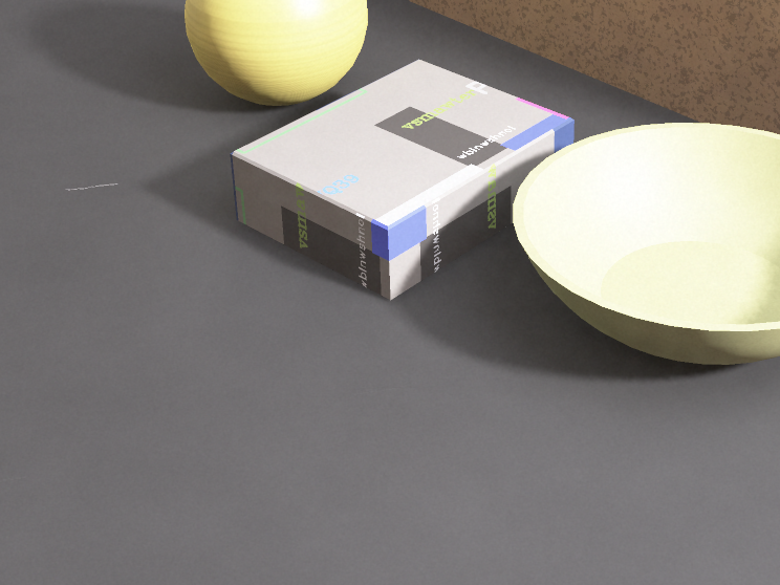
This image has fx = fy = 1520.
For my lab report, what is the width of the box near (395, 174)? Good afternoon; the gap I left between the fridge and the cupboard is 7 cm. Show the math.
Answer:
Depth ≈ 49.1 cm
Endpoints: (279, 241), (546, 108)
Size in pixels = √((546 − 279)² + (241 − 108)²) = 298 px
Actual size = depth × size in pixels / focal length = 49.1 × 298 / 1520 = 9.6 cm
